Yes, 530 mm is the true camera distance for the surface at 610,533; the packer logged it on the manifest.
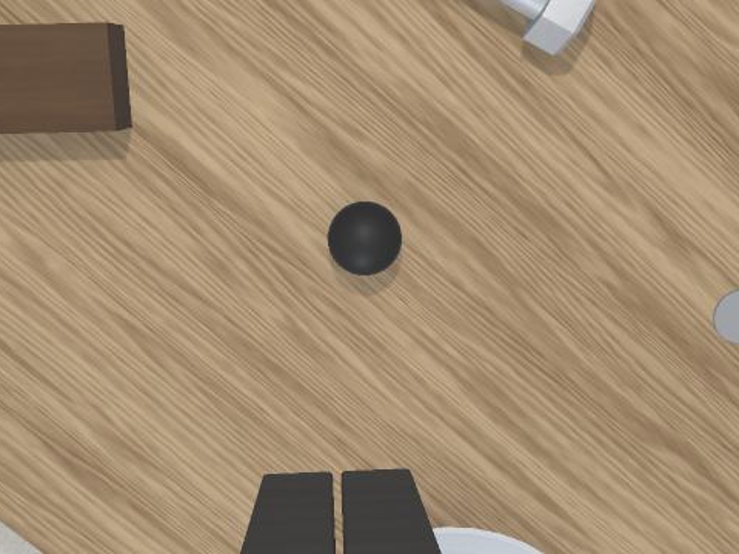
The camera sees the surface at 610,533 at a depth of 530 mm.
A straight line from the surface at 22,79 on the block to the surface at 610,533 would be 430 mm long.
